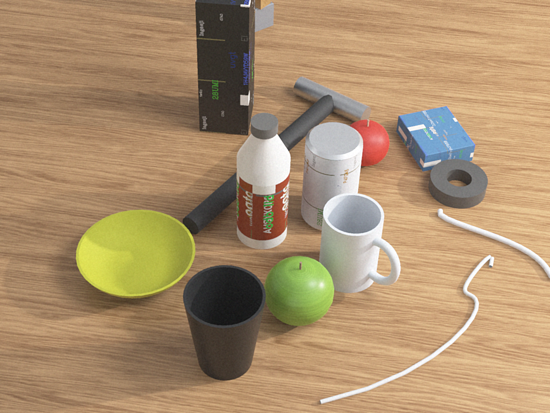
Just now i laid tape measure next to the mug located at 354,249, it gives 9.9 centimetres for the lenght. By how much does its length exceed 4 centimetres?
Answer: 5.9 centimetres
